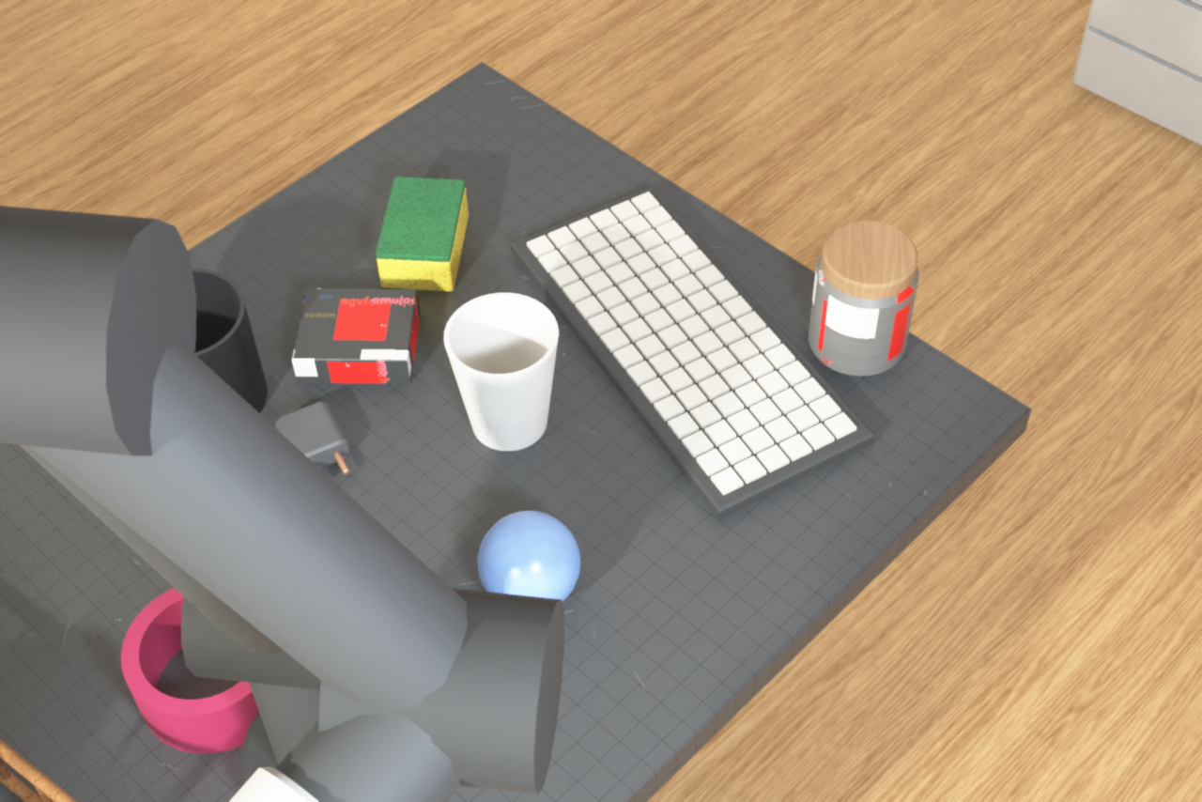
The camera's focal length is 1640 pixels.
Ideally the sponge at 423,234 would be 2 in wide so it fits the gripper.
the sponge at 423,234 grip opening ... 2.4 in
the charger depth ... 45.4 in
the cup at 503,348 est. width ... 2.8 in
